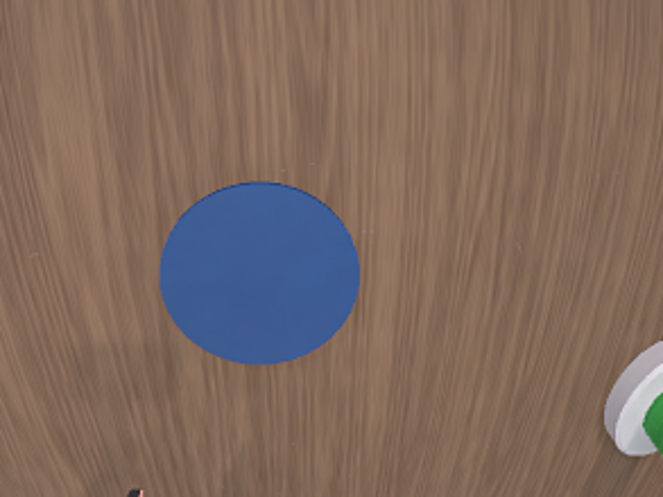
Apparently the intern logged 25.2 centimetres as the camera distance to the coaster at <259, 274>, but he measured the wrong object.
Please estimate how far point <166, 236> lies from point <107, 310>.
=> 5.2 centimetres
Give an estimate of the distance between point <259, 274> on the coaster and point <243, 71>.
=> 9.2 centimetres
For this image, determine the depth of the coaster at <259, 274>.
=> 23.2 centimetres
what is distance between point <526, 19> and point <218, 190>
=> 16 centimetres
